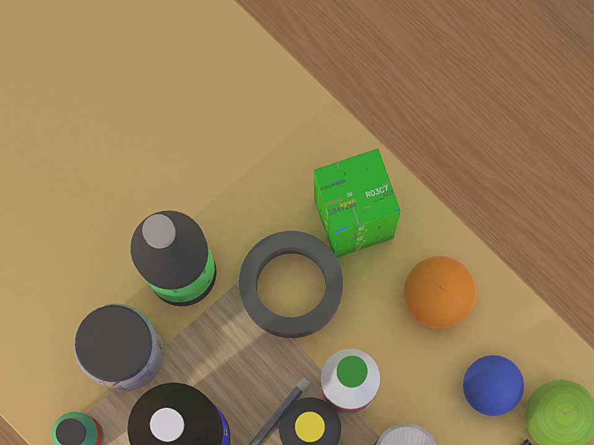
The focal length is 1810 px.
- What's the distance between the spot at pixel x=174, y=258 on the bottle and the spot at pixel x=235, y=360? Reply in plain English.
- Straight-line distance, the spot at pixel x=174, y=258 on the bottle to the spot at pixel x=235, y=360: 0.25 m.
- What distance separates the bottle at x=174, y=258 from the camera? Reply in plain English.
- The distance between the lens and the bottle at x=174, y=258 is 1.76 m.
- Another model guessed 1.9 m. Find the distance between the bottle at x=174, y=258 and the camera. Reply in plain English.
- Seen from the camera, the bottle at x=174, y=258 lies at a depth of 1.76 m.
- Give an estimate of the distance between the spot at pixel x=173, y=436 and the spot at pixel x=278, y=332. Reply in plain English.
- As the crow flies, the spot at pixel x=173, y=436 to the spot at pixel x=278, y=332 is 0.3 m.
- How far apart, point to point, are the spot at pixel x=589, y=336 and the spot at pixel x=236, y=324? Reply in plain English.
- The vector from the spot at pixel x=589, y=336 to the spot at pixel x=236, y=324 has a length of 0.82 m.
